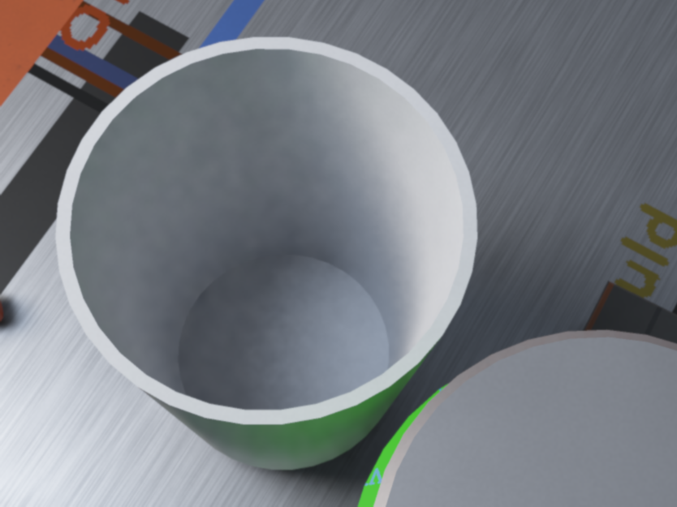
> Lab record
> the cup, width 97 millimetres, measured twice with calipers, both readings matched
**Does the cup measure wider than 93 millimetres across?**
Yes

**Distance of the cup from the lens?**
442 millimetres

